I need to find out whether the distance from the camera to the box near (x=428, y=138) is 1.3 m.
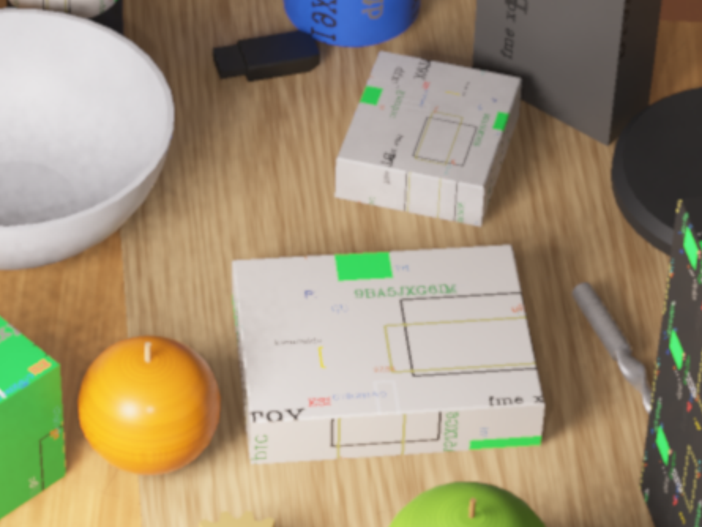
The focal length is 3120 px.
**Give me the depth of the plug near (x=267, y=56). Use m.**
It's 1.62 m away.

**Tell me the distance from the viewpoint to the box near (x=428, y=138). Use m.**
1.56 m, roughly.

